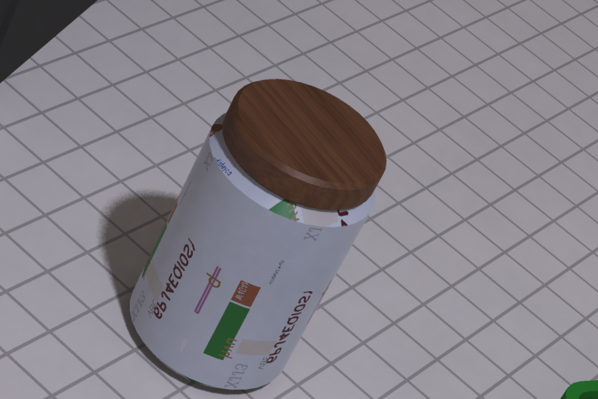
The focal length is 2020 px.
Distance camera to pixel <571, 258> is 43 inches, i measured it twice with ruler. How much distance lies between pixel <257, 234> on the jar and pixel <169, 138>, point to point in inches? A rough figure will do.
around 8 inches
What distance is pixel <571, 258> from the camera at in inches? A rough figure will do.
43 inches
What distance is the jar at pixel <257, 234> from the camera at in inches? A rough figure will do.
around 33 inches
